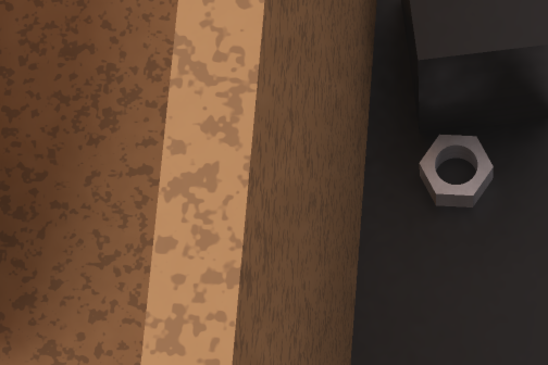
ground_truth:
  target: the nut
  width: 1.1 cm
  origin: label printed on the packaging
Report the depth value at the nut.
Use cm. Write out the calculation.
Actual span: about 1.1 cm (as stated)
Opposite edges: (420, 171), (493, 171)
Span in the image = 493 - 420 = 73 px
Focal length: about 2510 px
Depth = focal length * actual span / span in the image = 2510 * 1.1 / 73 = 37.8 cm
